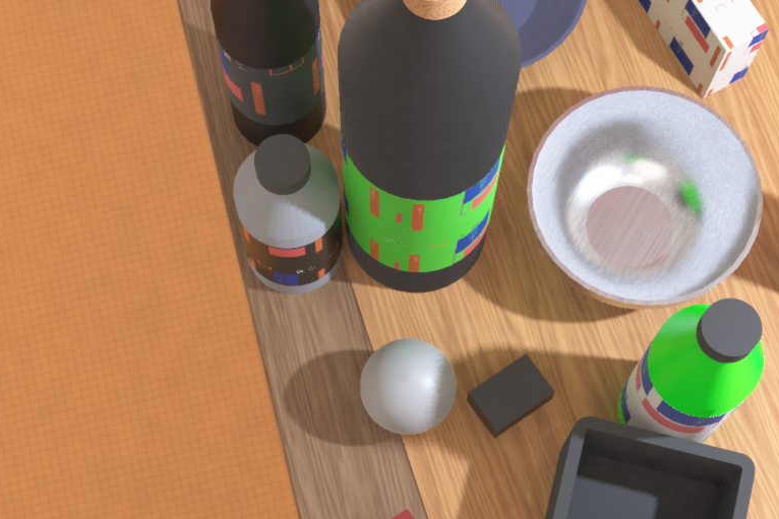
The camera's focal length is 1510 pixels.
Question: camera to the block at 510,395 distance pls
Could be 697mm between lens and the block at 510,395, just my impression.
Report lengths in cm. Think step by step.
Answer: Actual size ≈ 4.5 cm
Edges: (479, 417), (541, 374)
Size in pixels = √((541 - 479)² + (417 - 374)²) = 75 px
Depth = focal length · actual size / size in pixels = 1510 · 4.5 / 75 = 90.6 cm
